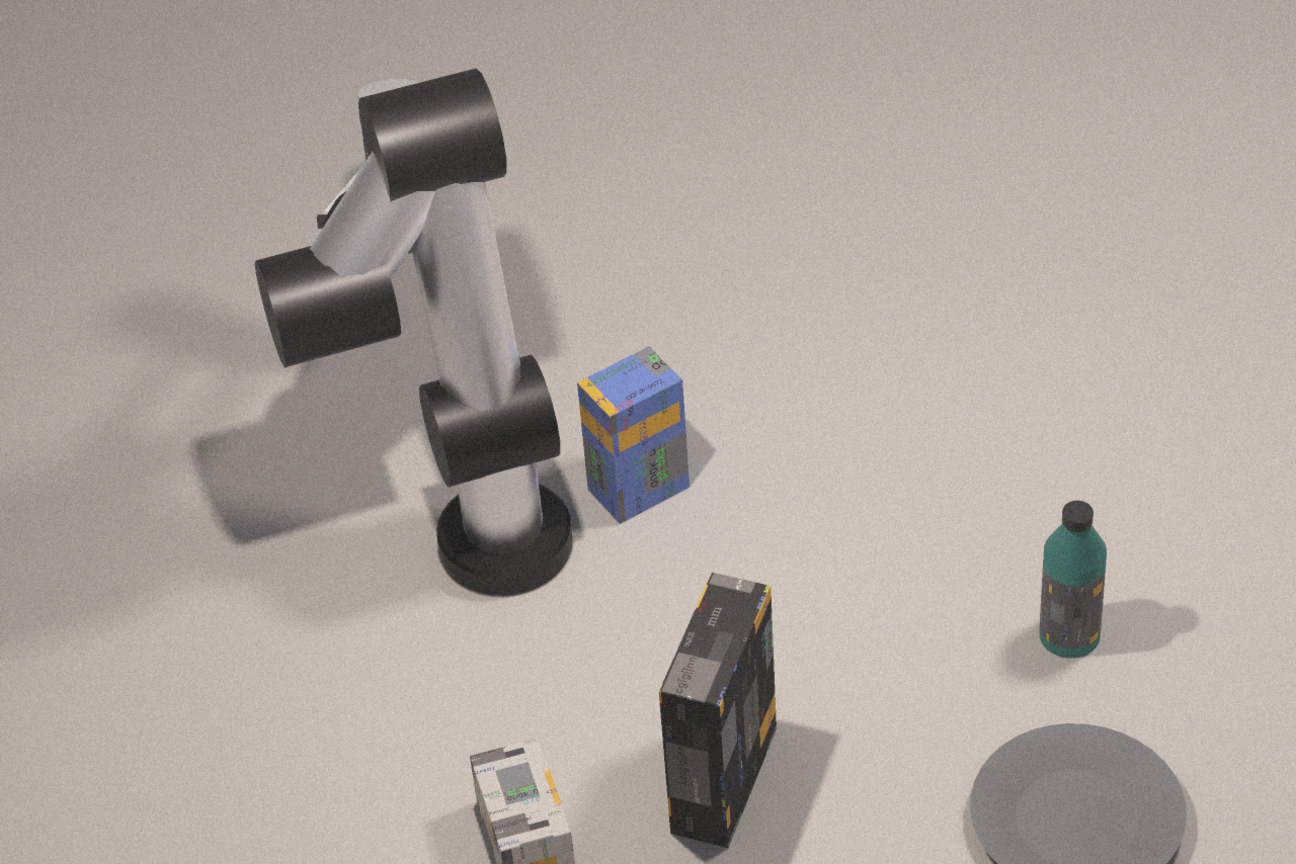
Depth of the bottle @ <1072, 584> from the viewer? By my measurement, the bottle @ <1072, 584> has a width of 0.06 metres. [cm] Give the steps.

True size = 6.0 cm (given)
Edges: (1042, 577), (1103, 581)
Size in pixels = √((1103 - 1042)² + (581 - 577)²) = 61 px
Focal length ≈ 3090 px
Distance from the camera = focal length × true size / size in pixels = 3090 × 6.0 / 61 = 303.9 cm
